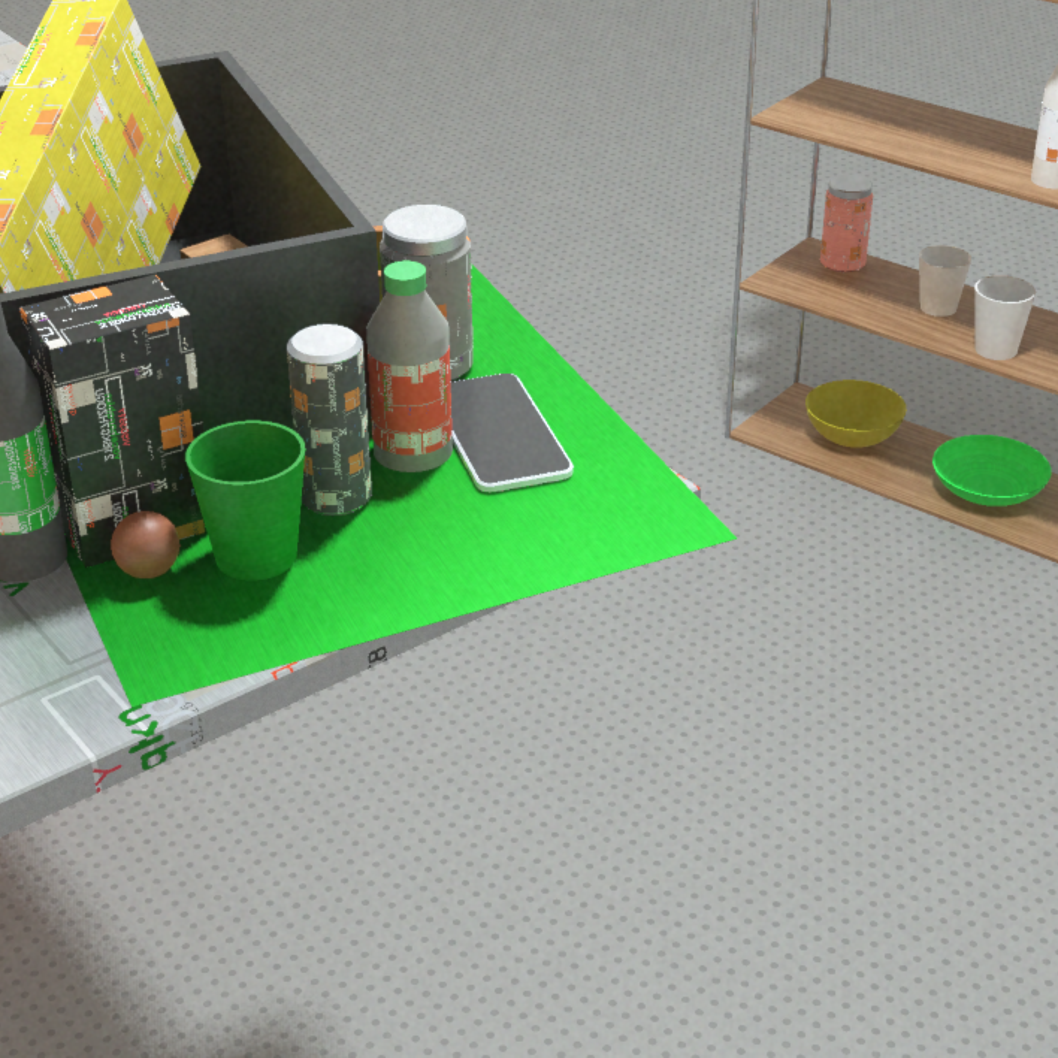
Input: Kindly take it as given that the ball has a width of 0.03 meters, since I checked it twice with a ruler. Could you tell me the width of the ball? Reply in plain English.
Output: 0.03 meters
